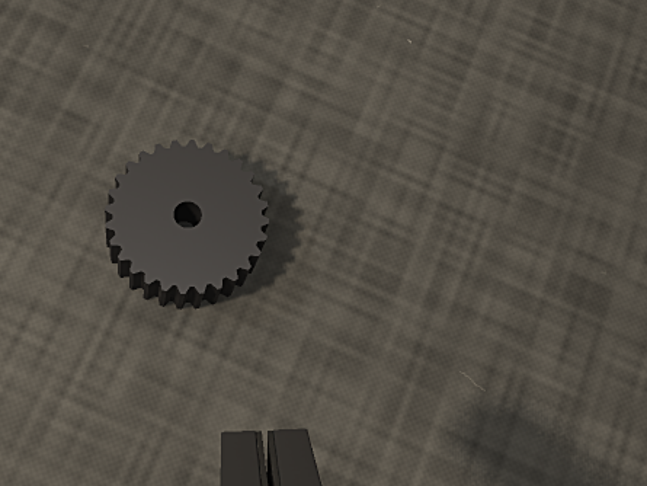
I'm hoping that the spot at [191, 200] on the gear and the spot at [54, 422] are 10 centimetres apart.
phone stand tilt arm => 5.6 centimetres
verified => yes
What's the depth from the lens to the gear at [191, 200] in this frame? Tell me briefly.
Somewhere near 26 centimetres.
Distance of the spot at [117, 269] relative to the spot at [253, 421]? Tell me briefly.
approx 5.9 centimetres
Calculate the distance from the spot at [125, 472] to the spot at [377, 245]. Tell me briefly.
10.1 centimetres
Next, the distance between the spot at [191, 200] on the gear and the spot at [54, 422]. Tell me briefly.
About 7.3 centimetres, straight-line.
